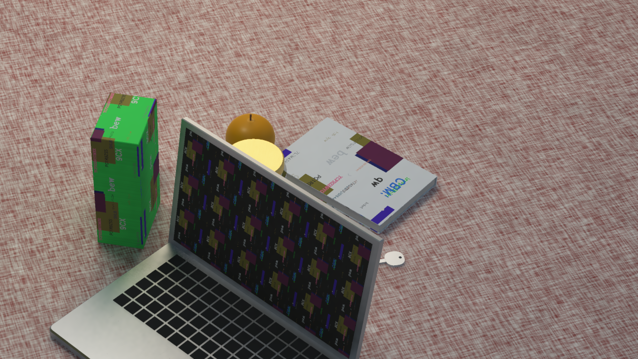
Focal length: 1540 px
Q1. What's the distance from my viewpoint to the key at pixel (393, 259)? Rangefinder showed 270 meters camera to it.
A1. About 1.99 meters, going by the photo. Is 270 meters a typo?

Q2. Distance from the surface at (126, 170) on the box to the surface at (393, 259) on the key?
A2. 0.36 meters

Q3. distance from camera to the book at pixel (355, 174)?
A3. 2.09 meters

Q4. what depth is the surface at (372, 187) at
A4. 2.07 meters

